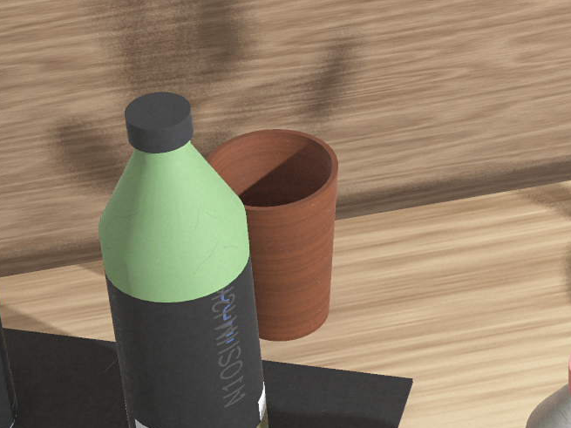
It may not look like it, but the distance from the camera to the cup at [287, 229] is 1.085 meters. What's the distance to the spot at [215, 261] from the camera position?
0.972 meters

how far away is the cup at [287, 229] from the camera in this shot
1.085 meters

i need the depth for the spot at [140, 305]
0.983 meters

